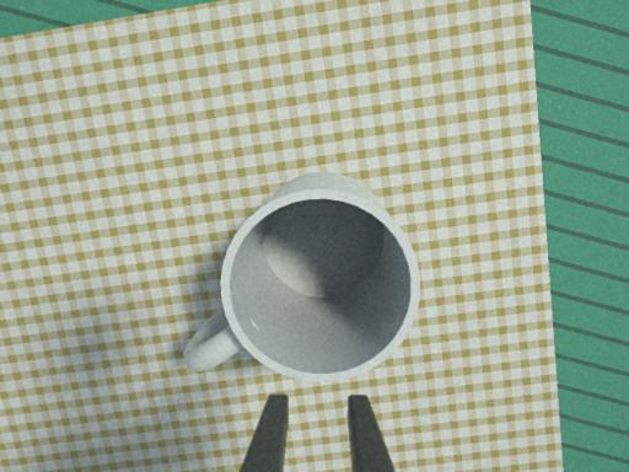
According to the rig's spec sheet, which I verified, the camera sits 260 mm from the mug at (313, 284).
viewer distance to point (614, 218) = 255 mm
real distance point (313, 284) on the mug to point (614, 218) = 153 mm
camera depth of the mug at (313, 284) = 260 mm
